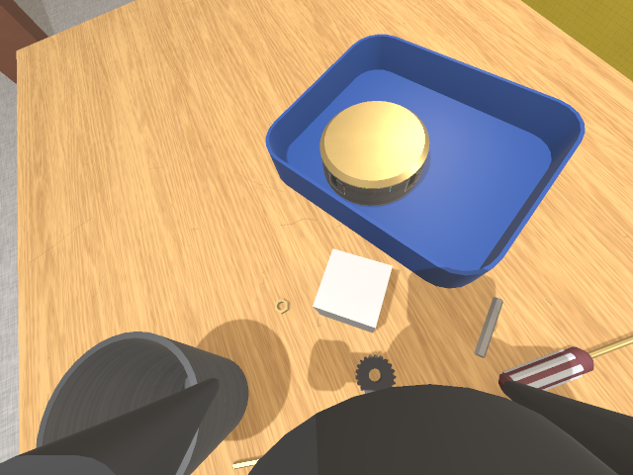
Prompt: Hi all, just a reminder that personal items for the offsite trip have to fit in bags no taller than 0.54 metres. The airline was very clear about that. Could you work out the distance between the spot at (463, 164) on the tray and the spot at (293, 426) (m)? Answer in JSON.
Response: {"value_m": 0.24}

